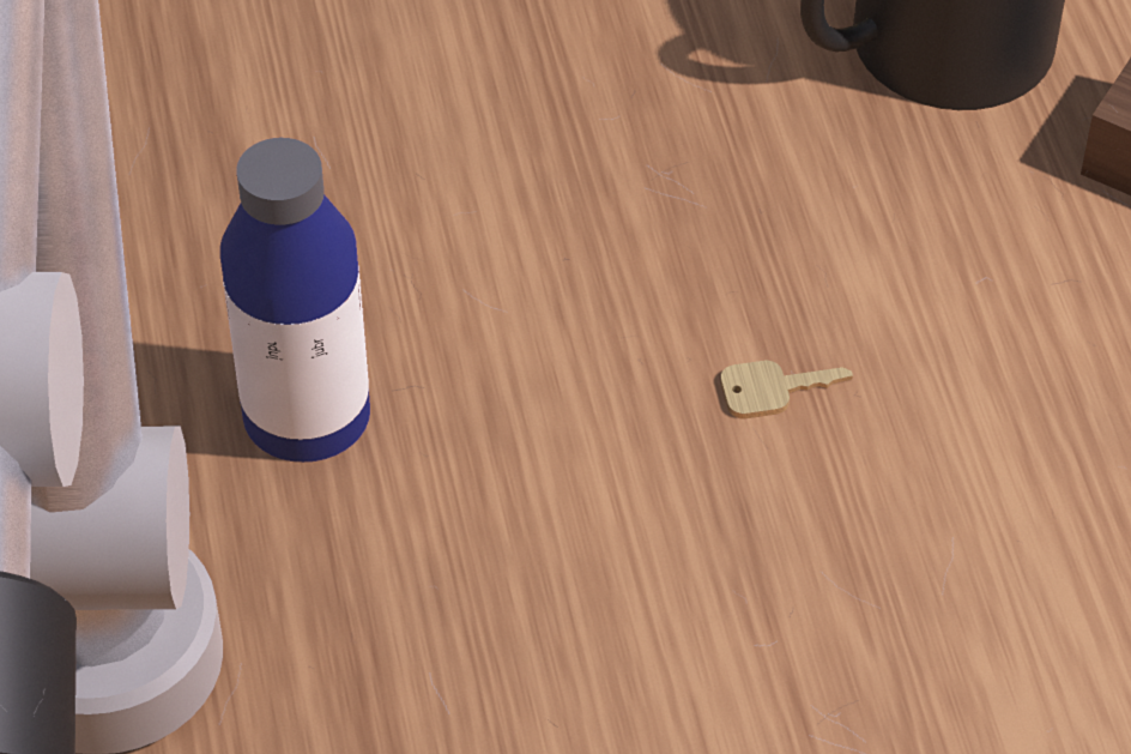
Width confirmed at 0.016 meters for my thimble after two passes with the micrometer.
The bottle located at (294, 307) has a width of 0.05 meters.
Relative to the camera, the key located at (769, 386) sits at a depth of 1.18 meters.
